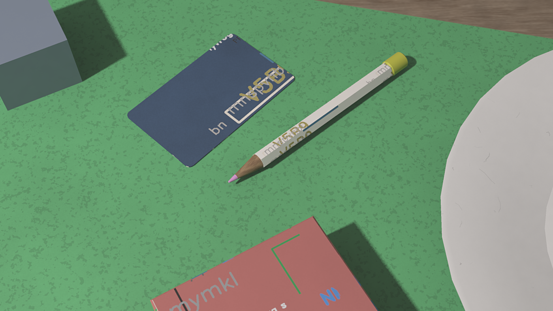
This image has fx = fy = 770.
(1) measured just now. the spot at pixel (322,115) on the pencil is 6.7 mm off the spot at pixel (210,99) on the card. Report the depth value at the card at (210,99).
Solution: 44.3 cm.
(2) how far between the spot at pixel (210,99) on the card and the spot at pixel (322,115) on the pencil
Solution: I think there's been a mix-up: it looks like 6.7 cm, not 6.7 mm.
